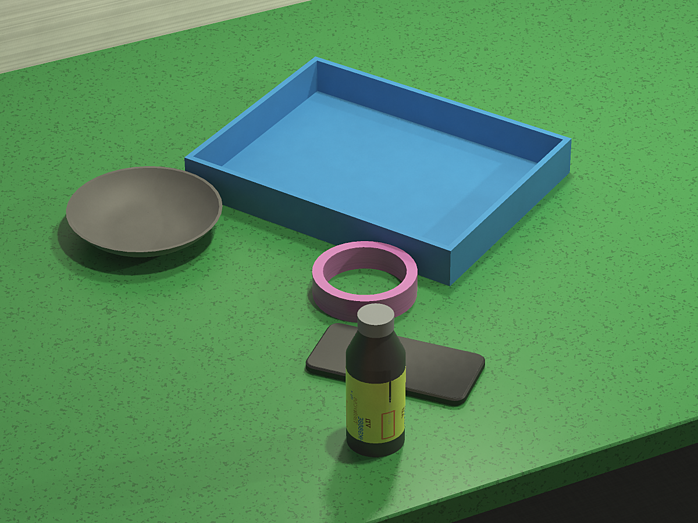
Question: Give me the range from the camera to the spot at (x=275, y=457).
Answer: around 2.1 m

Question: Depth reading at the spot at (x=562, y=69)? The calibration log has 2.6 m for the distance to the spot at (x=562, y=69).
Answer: 2.6 m

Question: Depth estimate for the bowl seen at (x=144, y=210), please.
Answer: around 2.4 m

